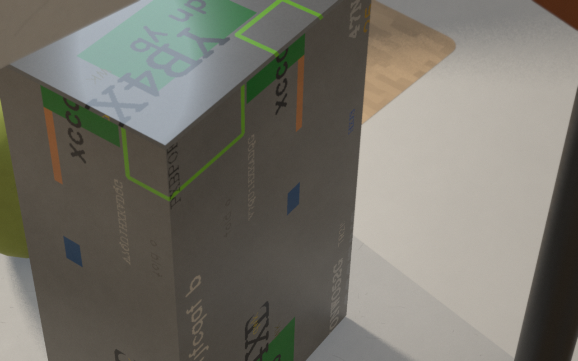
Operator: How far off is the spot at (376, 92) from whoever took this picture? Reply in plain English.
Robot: Somewhere near 1029 mm.
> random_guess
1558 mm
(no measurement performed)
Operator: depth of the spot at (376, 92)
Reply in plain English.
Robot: Approximately 1029 mm.
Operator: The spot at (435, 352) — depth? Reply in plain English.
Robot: It's about 479 mm away.
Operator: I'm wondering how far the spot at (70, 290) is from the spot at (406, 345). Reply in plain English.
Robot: The distance is about 144 mm.
